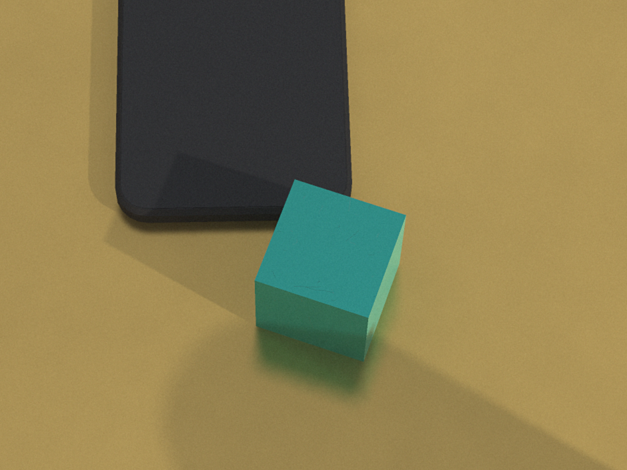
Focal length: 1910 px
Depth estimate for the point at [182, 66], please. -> about 0.633 meters
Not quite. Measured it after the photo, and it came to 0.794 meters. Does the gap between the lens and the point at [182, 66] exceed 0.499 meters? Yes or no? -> yes
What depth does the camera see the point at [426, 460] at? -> about 0.734 meters
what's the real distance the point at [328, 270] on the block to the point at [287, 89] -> about 0.105 meters
